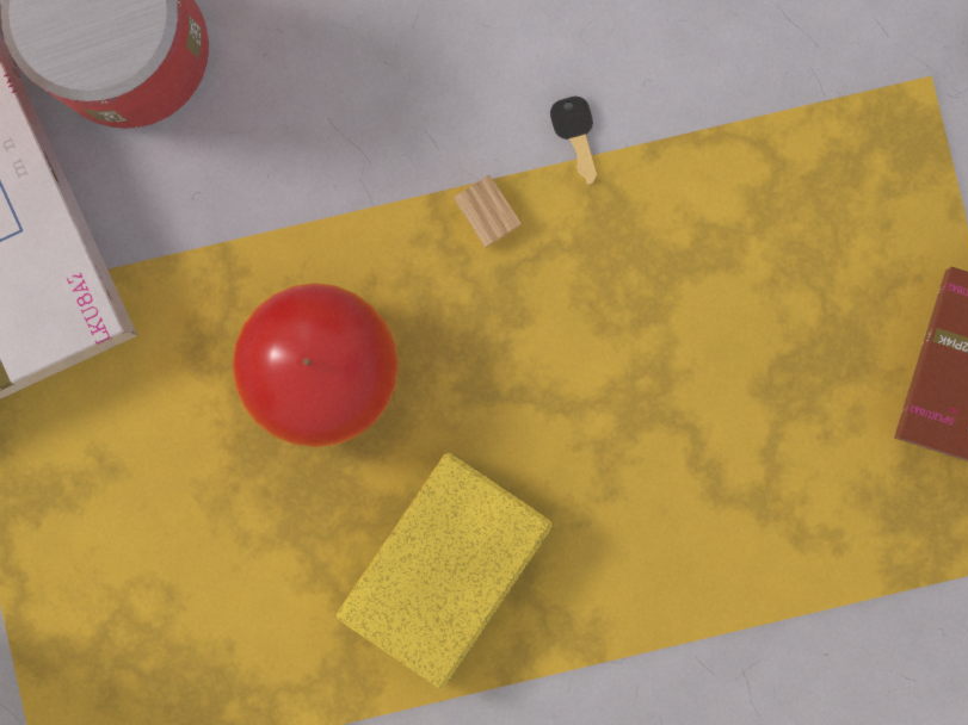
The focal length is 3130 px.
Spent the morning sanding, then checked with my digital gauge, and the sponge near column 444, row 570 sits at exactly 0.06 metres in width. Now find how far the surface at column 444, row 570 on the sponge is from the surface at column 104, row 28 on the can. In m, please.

0.29 metres

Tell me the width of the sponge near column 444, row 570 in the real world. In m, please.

0.06 metres

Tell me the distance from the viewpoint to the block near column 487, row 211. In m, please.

1.47 metres

